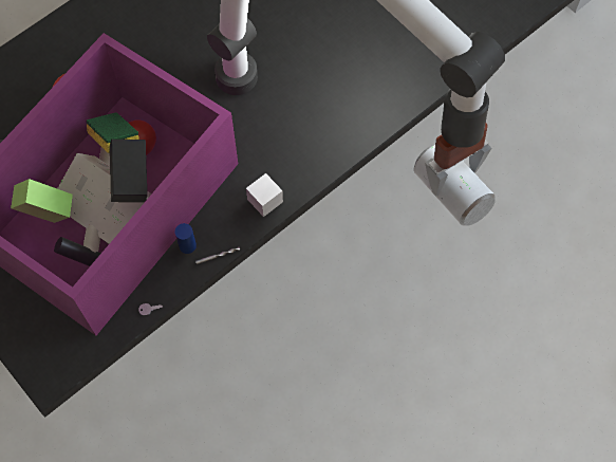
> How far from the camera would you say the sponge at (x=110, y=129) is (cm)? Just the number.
165
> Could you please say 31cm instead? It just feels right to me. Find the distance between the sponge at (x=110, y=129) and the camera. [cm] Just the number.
165
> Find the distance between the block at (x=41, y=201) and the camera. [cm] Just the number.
156
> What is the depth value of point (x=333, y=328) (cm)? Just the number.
254
